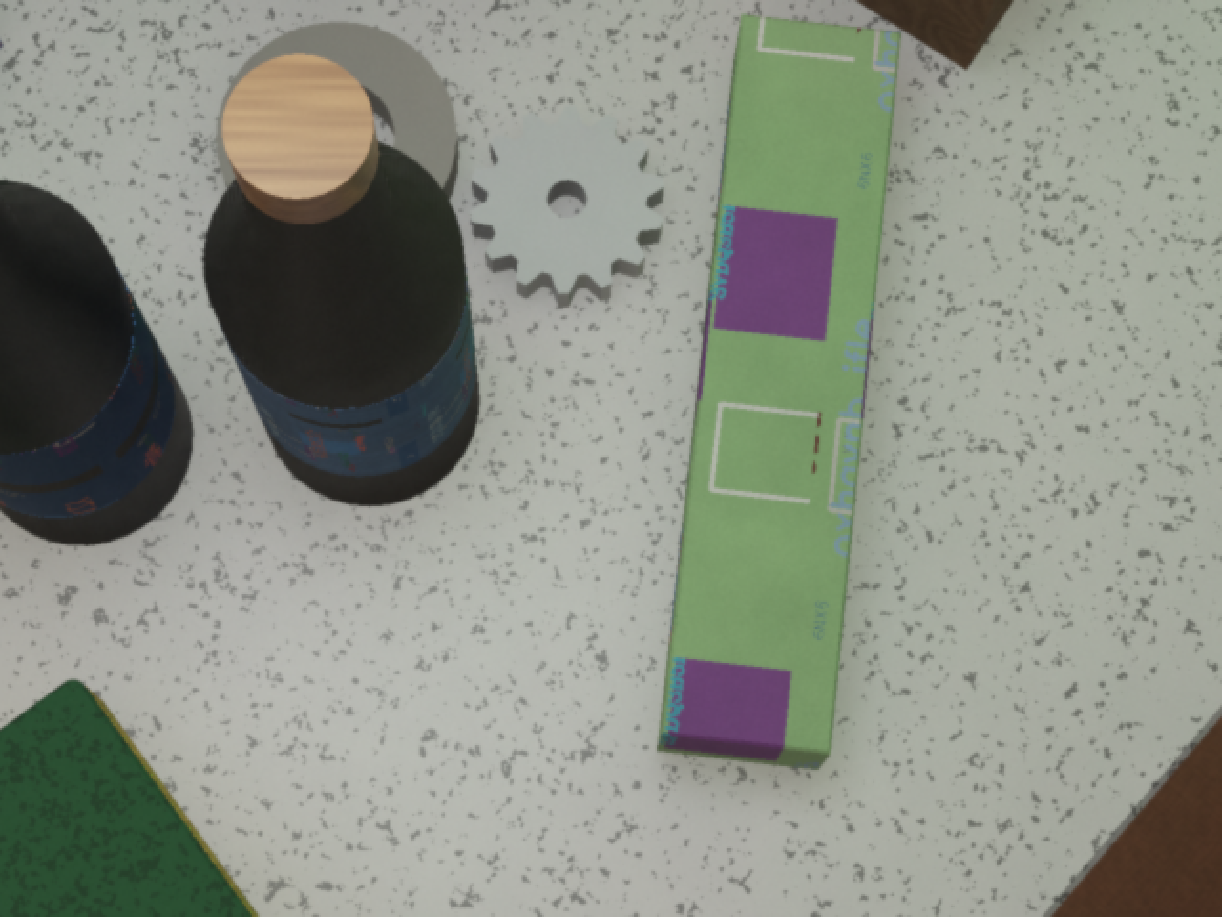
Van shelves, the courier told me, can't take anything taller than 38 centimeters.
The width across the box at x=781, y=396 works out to 4 centimeters.
